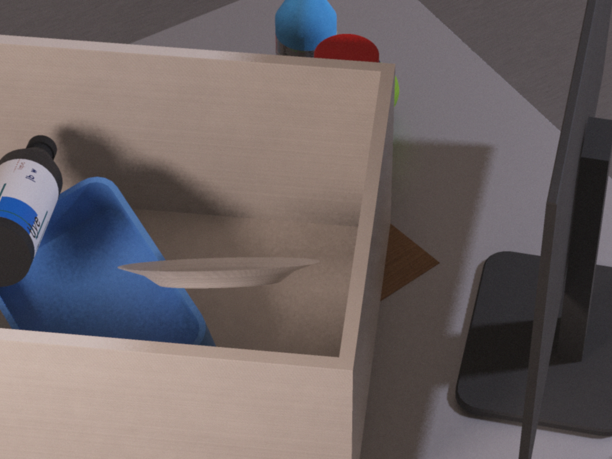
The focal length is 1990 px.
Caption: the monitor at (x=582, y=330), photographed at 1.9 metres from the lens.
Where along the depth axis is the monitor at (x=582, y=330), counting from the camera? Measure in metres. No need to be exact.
1.9 metres
